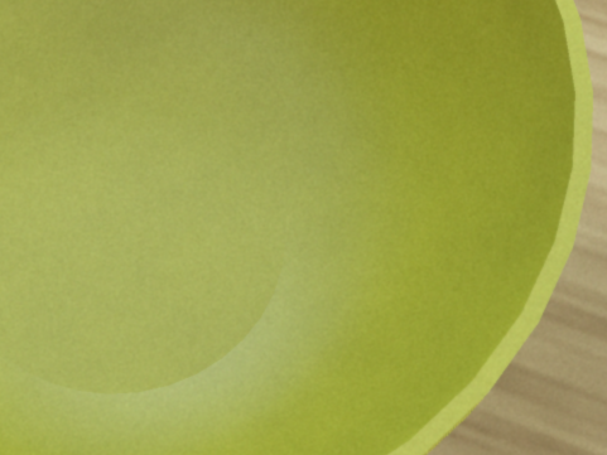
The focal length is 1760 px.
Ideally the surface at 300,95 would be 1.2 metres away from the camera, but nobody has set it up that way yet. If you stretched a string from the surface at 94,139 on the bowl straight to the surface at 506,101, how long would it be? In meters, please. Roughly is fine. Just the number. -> 0.09
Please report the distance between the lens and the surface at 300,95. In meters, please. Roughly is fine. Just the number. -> 0.36
